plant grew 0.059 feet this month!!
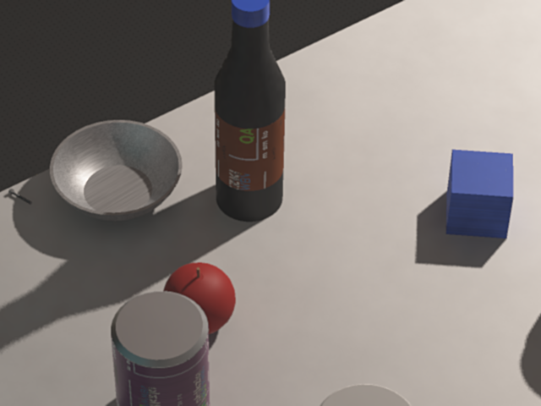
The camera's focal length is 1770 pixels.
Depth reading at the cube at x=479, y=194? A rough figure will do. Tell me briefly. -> Measured from the camera, the cube at x=479, y=194 is 5 feet away.
